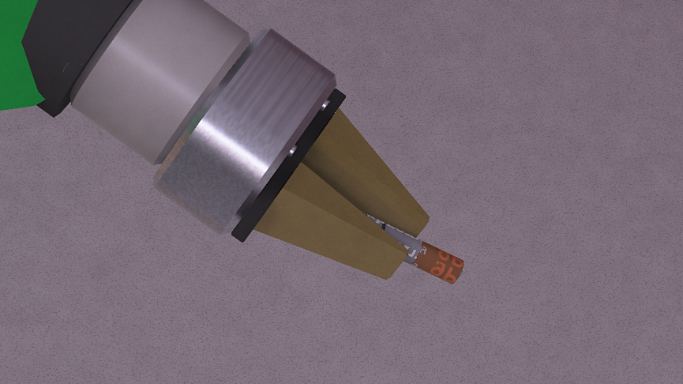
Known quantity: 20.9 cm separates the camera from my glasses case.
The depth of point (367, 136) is 289 cm.
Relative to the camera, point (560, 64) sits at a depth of 303.7 cm.
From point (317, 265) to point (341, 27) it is 48.3 cm.
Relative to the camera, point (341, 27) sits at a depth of 309.2 cm.
